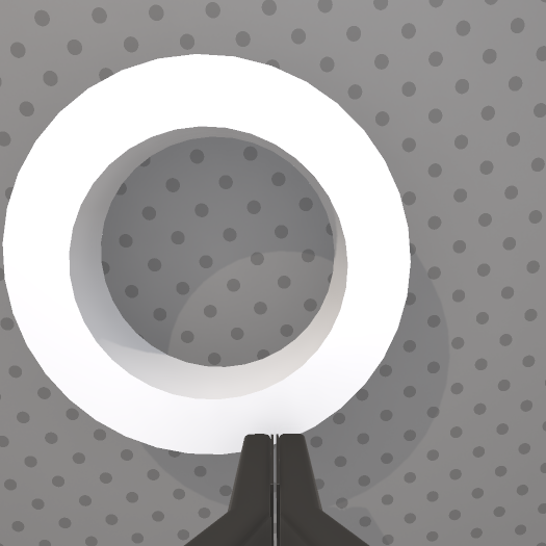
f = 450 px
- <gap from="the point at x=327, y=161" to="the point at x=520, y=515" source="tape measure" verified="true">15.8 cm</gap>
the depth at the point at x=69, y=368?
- 13.3 cm
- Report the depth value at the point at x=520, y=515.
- 17.4 cm
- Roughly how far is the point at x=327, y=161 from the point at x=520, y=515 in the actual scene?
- 15.8 cm
